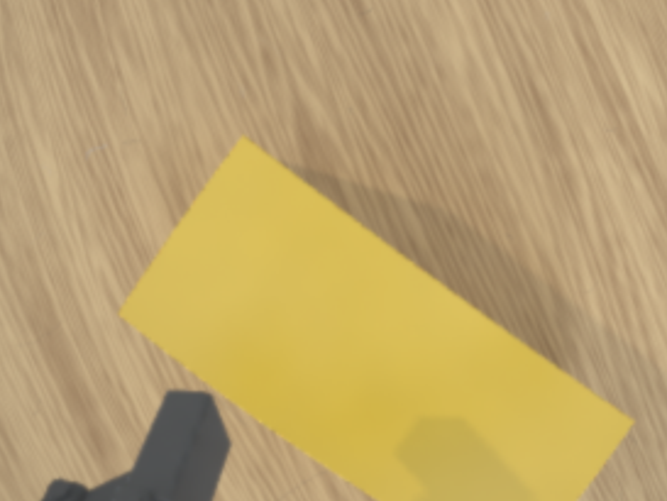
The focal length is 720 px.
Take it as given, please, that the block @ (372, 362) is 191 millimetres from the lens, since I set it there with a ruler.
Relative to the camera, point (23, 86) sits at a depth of 256 millimetres.
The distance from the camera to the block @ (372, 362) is 191 millimetres.
